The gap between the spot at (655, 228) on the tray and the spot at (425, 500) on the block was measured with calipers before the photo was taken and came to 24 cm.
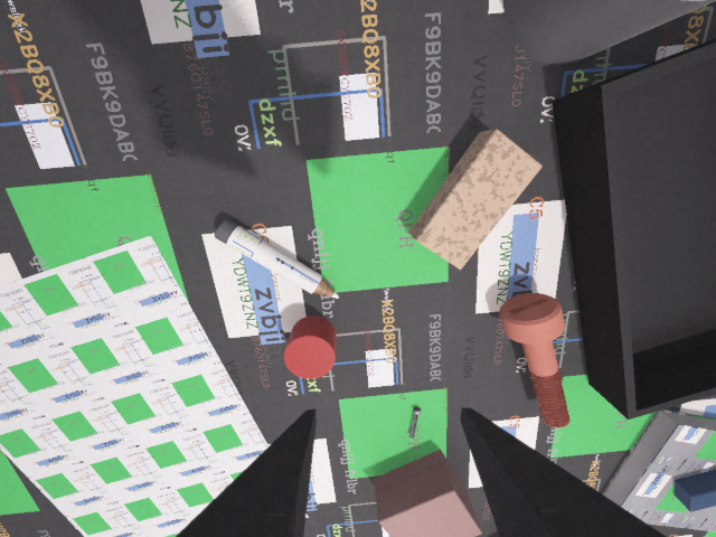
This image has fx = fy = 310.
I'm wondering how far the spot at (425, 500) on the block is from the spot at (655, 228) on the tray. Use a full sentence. The Euclidean distance from the spot at (655, 228) on the tray to the spot at (425, 500) on the block measures 24 cm.
